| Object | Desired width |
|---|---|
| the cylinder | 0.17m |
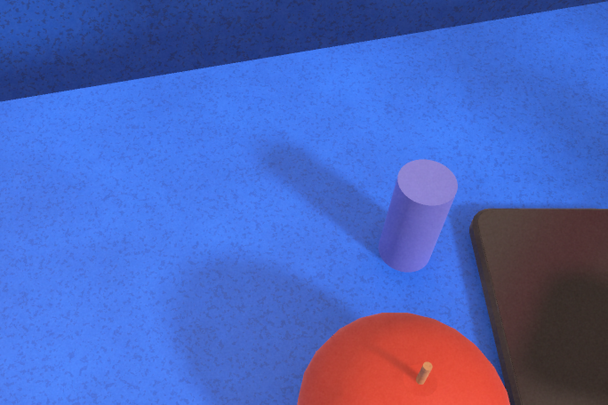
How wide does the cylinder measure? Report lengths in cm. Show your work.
Distance from the camera ≈ 25.7 cm
Opposite edges: (389, 205), (442, 226)
Size in the image = √((442 - 389)² + (226 - 205)²) = 57 px
Focal length ≈ 670 px
Real size = distance from the camera × size in the image / focal length = 25.7 × 57 / 670 = 2.2 cm
